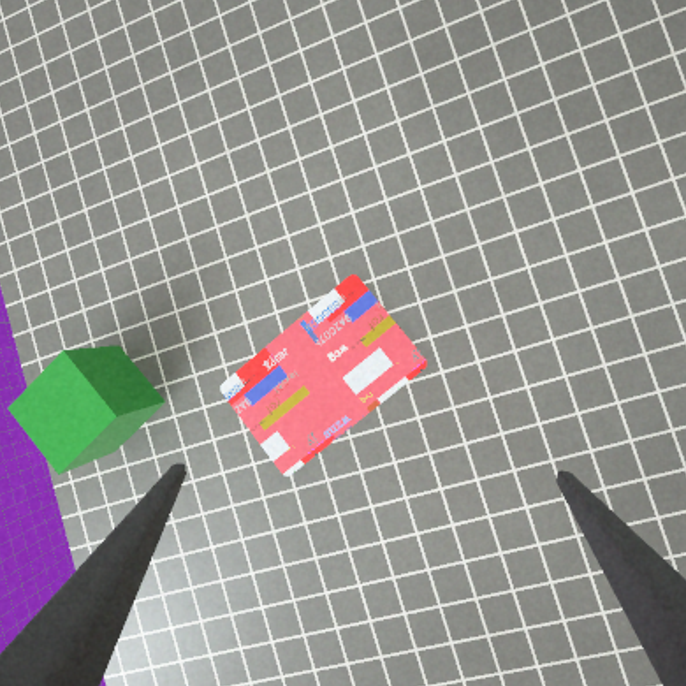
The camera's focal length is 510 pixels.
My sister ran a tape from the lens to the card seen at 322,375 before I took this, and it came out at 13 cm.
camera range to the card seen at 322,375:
13 cm
